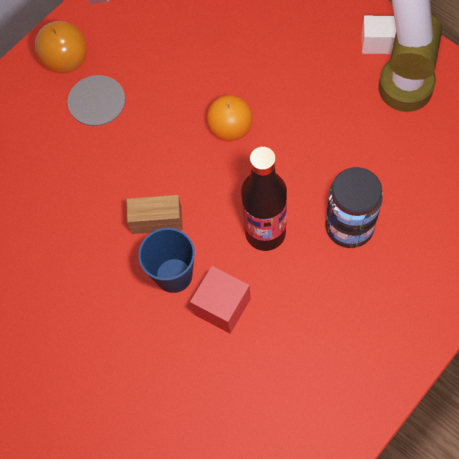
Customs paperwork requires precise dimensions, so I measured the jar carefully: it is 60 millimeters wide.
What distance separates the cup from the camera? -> Measured from the camera, the cup is 1084 millimeters away.
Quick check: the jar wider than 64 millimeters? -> no
